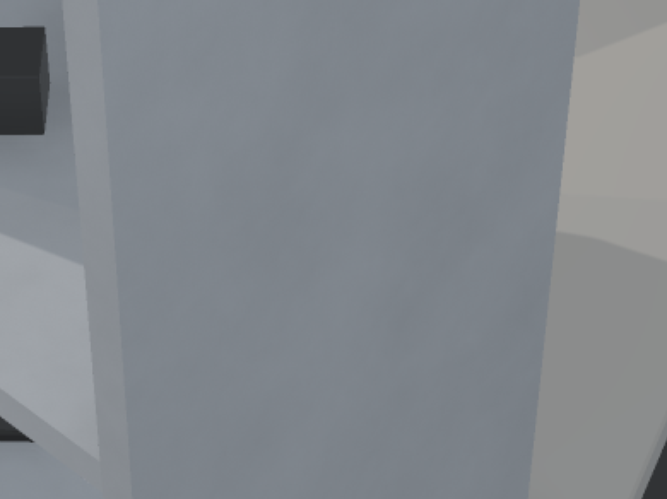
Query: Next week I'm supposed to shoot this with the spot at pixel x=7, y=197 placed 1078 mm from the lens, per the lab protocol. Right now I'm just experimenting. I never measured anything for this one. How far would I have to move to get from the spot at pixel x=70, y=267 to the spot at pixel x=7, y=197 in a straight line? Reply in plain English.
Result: The distance is about 56 mm.
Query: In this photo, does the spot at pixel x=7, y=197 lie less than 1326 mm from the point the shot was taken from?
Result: Yes.
